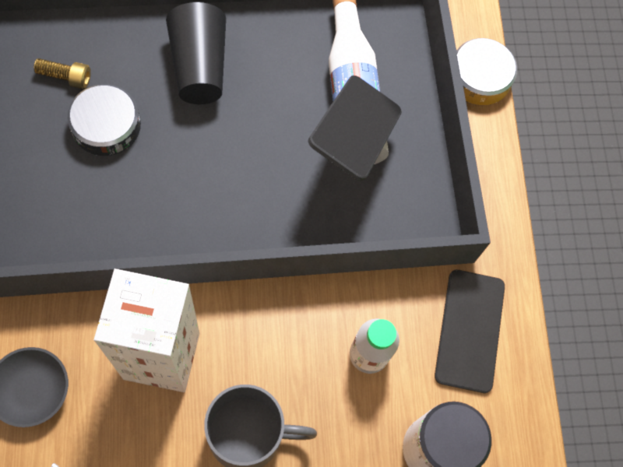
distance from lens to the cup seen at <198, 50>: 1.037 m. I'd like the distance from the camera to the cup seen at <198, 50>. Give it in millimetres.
1037 millimeters
